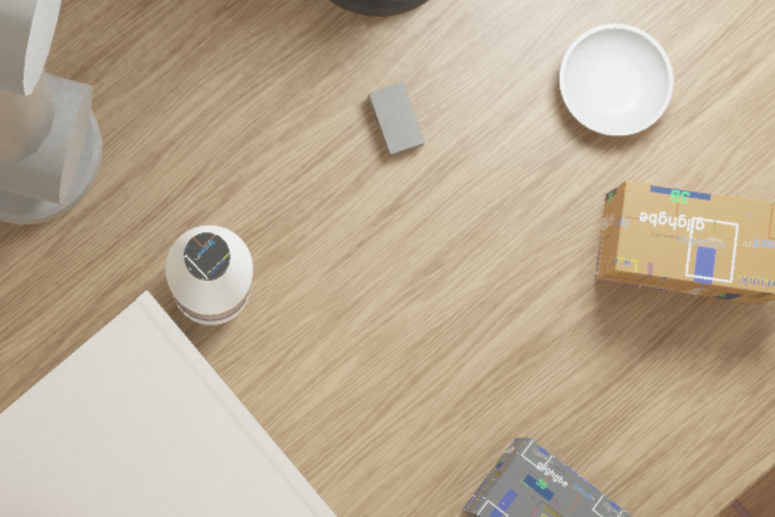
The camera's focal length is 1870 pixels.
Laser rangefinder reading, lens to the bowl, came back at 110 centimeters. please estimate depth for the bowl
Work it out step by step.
Depth = 110.0 cm (from the question)
Answer: 110.0 cm
